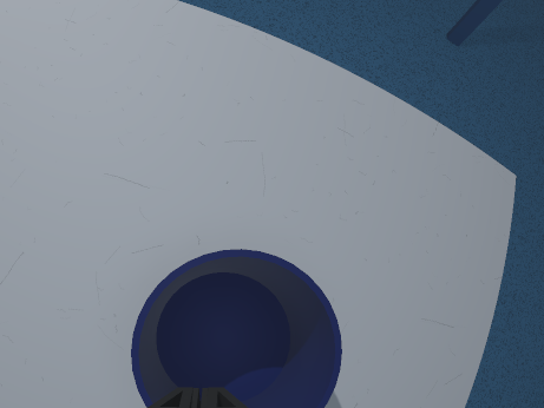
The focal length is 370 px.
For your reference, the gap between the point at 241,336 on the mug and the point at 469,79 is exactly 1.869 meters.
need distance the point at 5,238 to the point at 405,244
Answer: Approximately 0.267 meters.
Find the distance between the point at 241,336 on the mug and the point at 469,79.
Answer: 1.869 meters.
